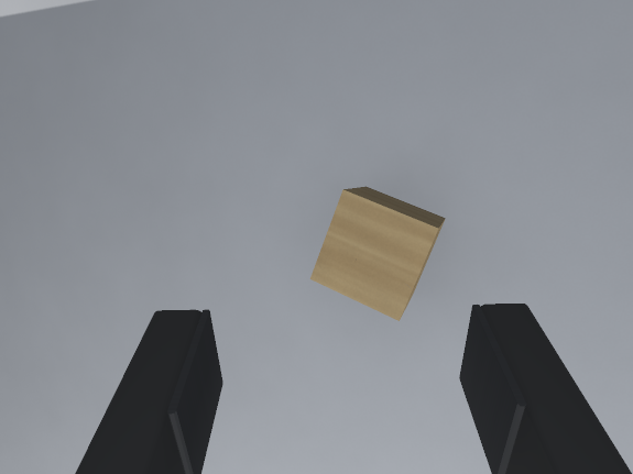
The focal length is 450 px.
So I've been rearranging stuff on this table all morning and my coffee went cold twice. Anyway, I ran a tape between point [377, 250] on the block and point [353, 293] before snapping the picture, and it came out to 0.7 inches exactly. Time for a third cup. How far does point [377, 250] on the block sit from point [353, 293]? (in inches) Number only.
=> 0.7
